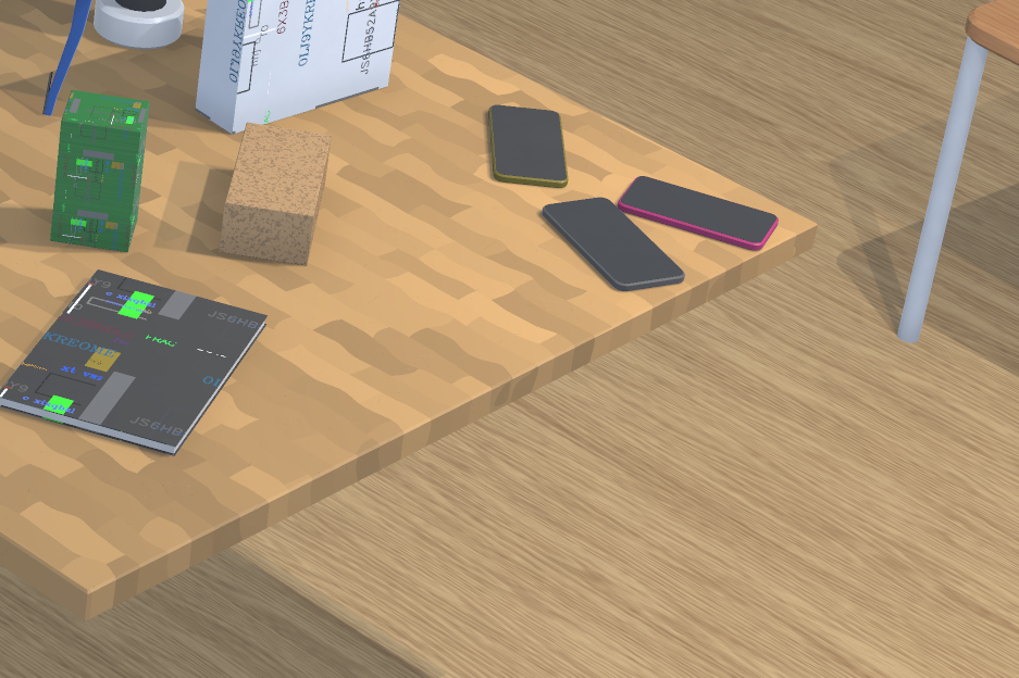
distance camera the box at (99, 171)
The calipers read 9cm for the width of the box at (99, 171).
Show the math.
Real span ≈ 9.0 cm, as given
Edges: (57, 166), (141, 175)
Apparent span = sqrt((141 - 57)^2 + (175 - 166)^2) = 84 px
Focal length ≈ 3480 px
Distance = focal length * real span / apparent span = 3480 * 9.0 / 84 = 372.9 cm
